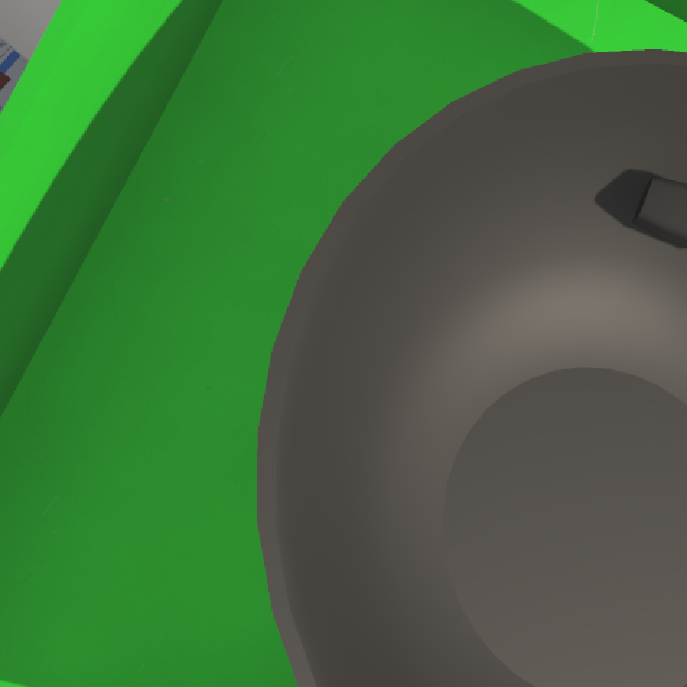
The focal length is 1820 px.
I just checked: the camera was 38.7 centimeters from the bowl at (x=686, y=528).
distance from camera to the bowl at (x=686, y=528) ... 38.7 centimeters
